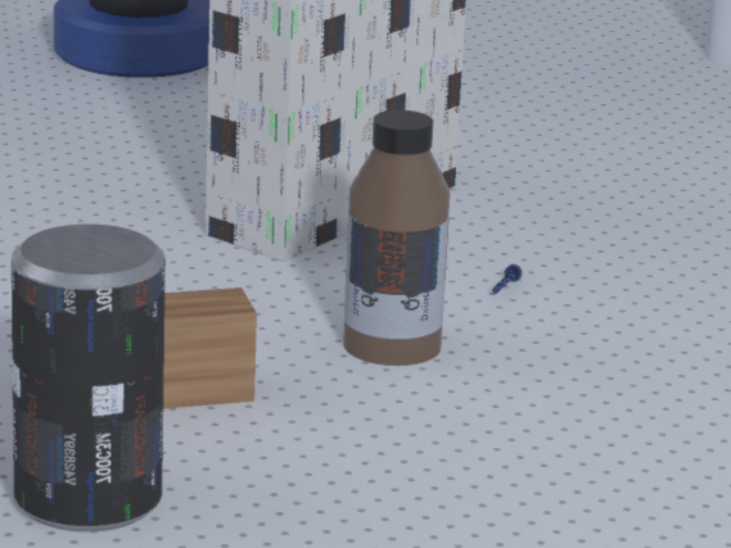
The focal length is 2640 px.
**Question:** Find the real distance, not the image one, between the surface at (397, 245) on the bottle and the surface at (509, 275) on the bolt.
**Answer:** Looks like 140 millimeters.

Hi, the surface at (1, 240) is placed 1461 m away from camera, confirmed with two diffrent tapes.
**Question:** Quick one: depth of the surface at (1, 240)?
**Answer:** That 1461 m doesn't fit this picture. I'd estimate 1461 millimeters.

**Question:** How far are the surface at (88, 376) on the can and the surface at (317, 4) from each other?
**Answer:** My estimate is 357 millimeters.

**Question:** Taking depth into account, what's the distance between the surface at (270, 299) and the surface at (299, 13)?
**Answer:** 153 millimeters or so.

